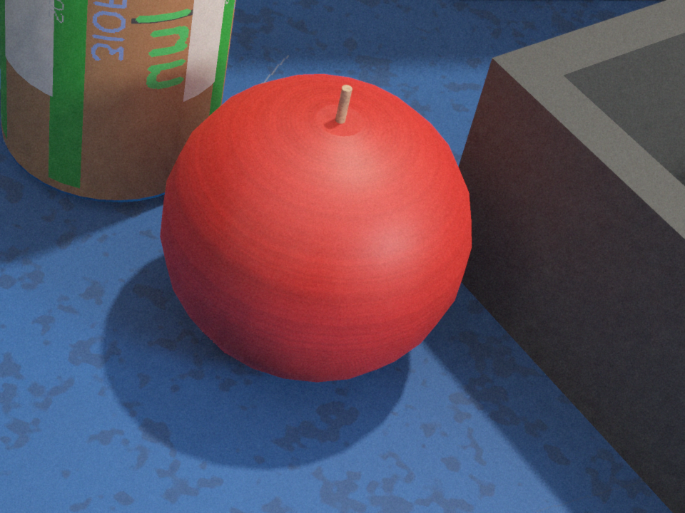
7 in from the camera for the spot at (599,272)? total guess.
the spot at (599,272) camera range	14 in
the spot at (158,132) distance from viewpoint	15 in
